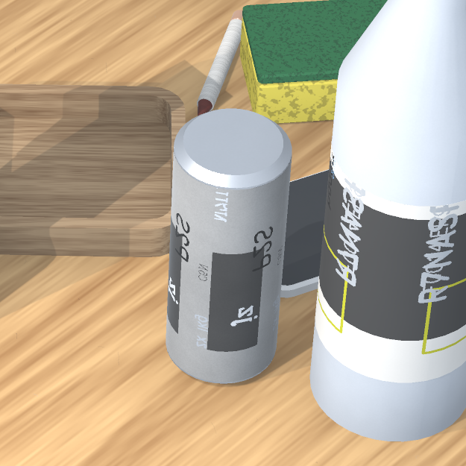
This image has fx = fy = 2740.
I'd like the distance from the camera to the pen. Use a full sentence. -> The camera sees the pen at a depth of 1.46 m.
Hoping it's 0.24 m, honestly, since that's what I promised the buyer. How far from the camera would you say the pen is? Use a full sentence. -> The depth at the pen is 1.46 m.
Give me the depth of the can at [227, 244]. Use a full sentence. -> The can at [227, 244] has a depth from the camera of 1.23 m.
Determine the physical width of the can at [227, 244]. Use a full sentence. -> The width across the can at [227, 244] works out to 0.05 m.
